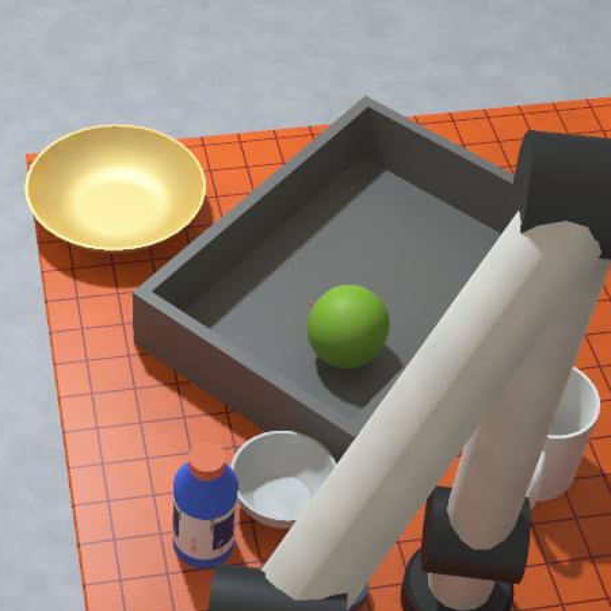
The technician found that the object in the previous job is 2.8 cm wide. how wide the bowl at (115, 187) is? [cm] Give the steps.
Distance ≈ 151.5 cm
Opposite edges: (26, 188), (205, 188)
Size in the image = 205 - 26 = 179 px
Focal length ≈ 1440 px
True size = distance · size in the image / focal length = 151.5 · 179 / 1440 = 18.8 cm
